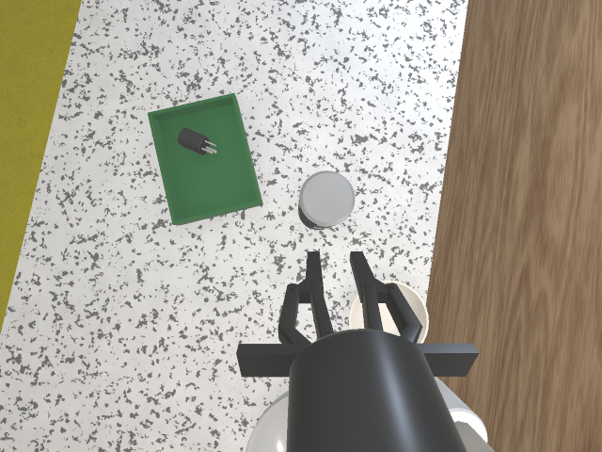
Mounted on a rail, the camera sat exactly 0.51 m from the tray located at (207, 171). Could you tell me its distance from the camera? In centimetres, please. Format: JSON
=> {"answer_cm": 51}
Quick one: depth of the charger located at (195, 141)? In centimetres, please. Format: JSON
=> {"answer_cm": 47.5}
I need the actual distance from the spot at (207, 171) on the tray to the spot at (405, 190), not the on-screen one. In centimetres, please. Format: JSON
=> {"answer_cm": 41.4}
